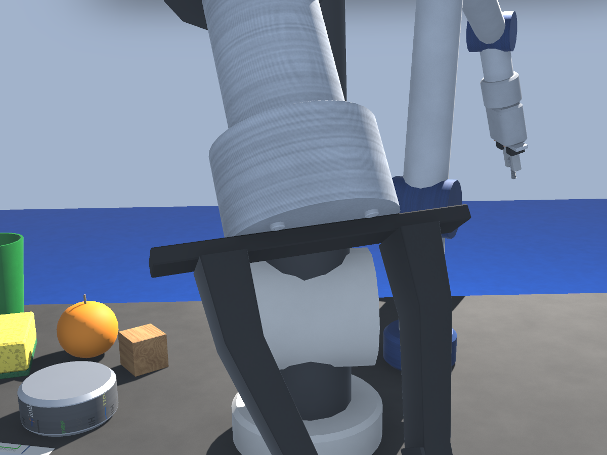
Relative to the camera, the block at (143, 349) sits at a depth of 70.1 cm.
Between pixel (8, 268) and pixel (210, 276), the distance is 66.4 cm.
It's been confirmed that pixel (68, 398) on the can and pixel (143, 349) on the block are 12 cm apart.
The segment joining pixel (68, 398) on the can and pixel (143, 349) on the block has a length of 12 cm.
